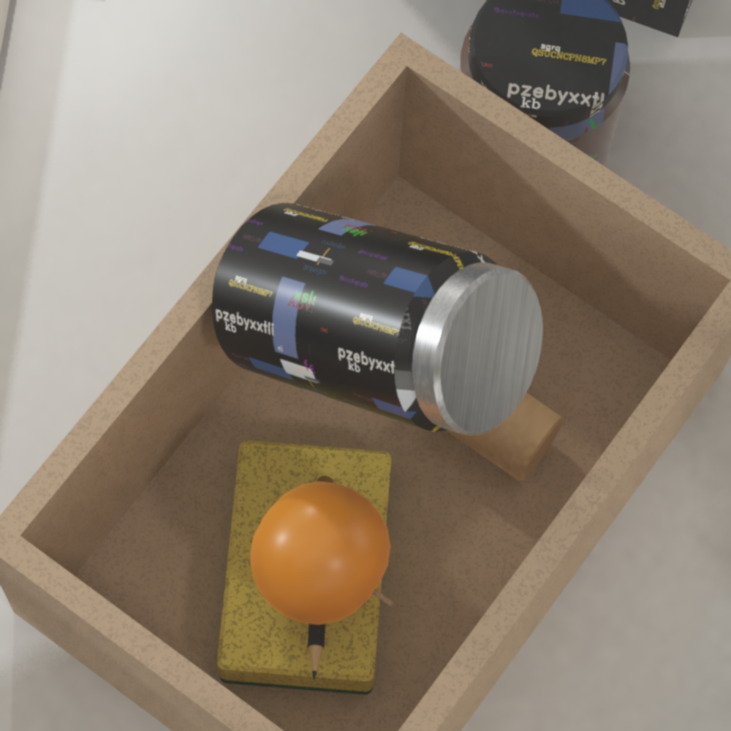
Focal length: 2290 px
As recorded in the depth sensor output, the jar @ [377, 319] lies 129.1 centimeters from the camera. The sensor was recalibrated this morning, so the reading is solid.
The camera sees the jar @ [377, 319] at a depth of 129.1 centimeters.
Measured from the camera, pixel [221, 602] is 149.5 centimeters away.
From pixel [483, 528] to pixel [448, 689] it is 22.1 centimeters.
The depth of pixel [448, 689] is 131.2 centimeters.
